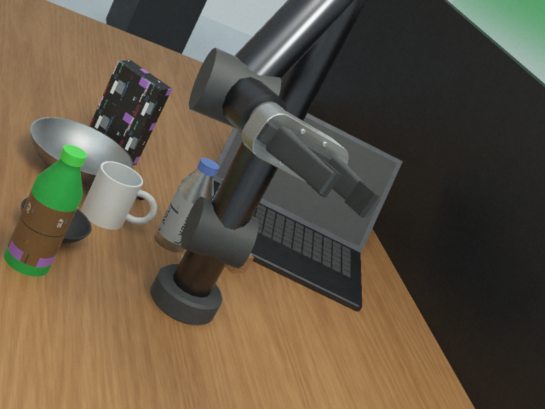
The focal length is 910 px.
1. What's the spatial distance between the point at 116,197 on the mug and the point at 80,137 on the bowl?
The straight-line distance between the point at 116,197 on the mug and the point at 80,137 on the bowl is 228 millimetres.
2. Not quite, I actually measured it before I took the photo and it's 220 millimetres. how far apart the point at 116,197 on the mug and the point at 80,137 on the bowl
Taking depth into account, the point at 116,197 on the mug and the point at 80,137 on the bowl are 220 millimetres apart.
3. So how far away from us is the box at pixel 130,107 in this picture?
The box at pixel 130,107 sits 1458 millimetres from the camera.
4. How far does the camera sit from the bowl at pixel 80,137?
The scene depth at the bowl at pixel 80,137 is 1445 millimetres.
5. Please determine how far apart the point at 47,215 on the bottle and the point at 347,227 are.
In the real scene, the point at 47,215 on the bottle and the point at 347,227 are separated by 675 millimetres, point to point.
